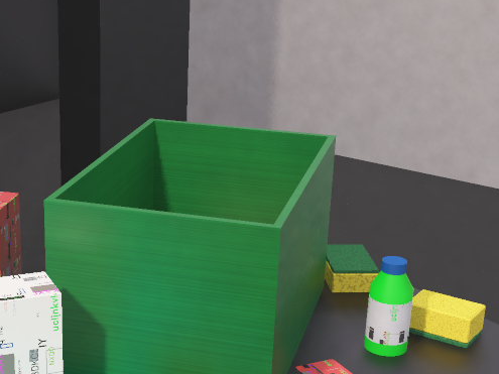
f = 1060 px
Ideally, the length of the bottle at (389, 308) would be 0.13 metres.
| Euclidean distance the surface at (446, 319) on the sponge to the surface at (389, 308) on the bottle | 0.1 metres. |
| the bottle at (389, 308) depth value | 1.27 metres. |
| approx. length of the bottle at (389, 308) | 0.12 metres. |
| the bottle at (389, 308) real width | 0.05 metres. |
